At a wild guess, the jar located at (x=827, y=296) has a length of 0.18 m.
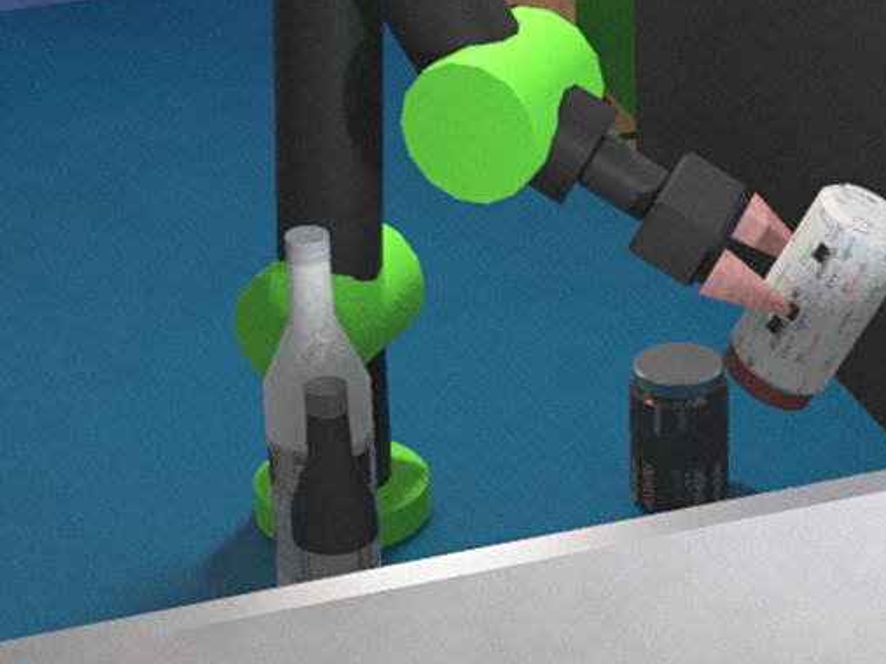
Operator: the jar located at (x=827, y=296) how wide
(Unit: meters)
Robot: 0.07
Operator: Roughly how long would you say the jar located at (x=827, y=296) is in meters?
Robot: 0.16
